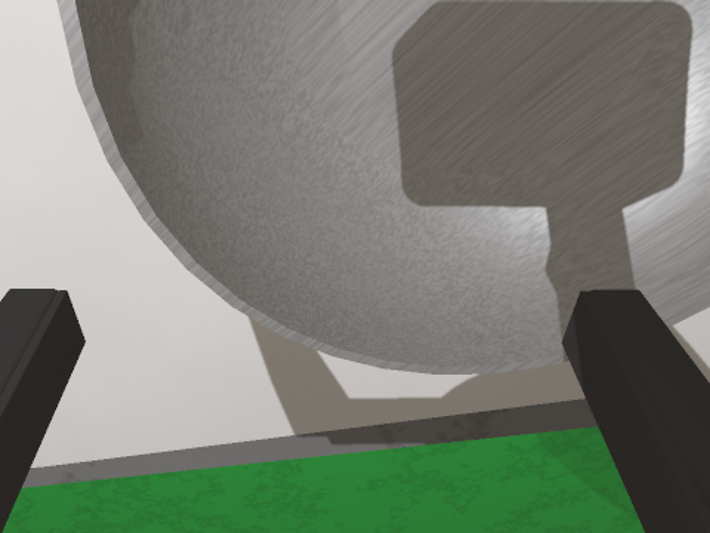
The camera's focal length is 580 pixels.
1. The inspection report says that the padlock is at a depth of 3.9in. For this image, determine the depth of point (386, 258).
6.6in
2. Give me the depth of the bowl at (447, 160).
6.7in
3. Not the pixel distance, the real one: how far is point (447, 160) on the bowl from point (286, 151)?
1.9in
